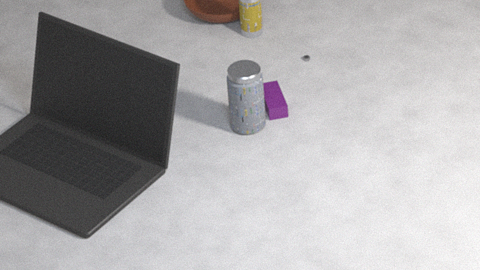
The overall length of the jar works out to 0.14 m.
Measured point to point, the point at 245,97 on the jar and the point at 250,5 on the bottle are 0.34 m apart.
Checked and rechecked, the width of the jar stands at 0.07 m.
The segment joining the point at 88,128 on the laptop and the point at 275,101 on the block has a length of 0.38 m.
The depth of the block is 3.5 m.
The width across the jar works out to 0.07 m.
